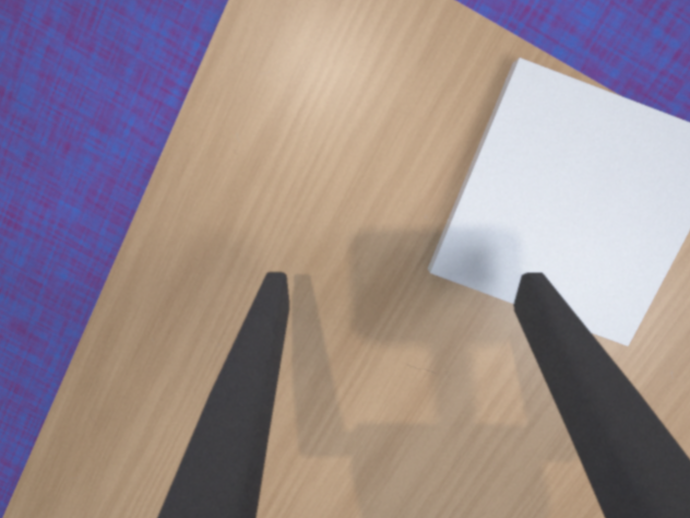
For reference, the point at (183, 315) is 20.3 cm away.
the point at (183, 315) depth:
20.3 cm.
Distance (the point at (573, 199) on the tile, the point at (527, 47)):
6.1 cm.
